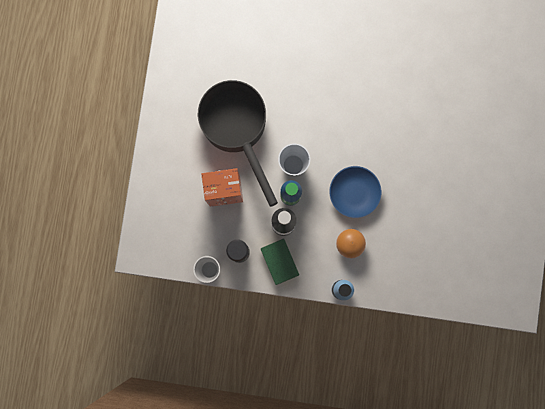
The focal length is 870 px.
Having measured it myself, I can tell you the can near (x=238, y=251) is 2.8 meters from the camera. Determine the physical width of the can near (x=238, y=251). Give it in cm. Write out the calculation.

Depth ≈ 280.0 cm (given)
Endpoints: (227, 245), (248, 256)
Size in the image = √((248 − 227)² + (256 − 245)²) = 24 px
True size = depth × size in the image / focal length = 280.0 × 24 / 870 = 7.7 cm
